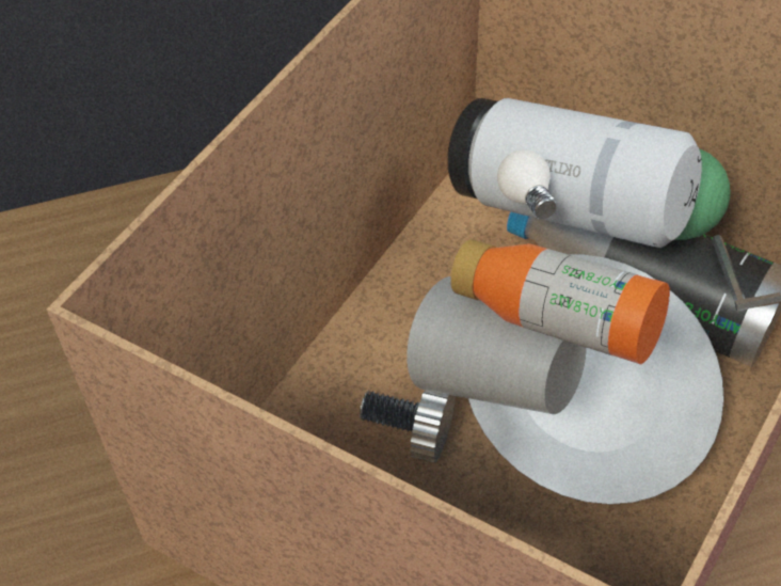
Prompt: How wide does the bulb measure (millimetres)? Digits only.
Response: 27

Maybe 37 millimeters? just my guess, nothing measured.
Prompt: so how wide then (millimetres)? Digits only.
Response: 27

